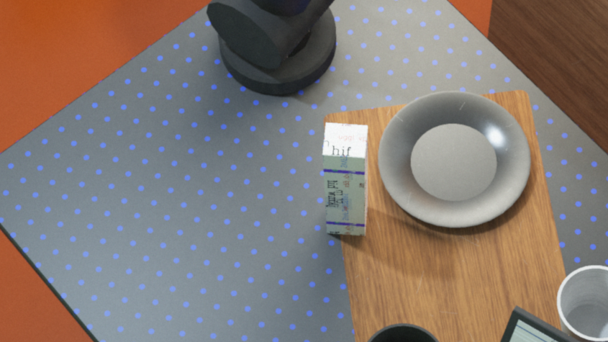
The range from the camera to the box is 5.9 feet.
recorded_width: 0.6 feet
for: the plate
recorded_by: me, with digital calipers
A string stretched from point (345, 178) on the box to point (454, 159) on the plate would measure 0.7 feet.
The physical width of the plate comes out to 0.6 feet.
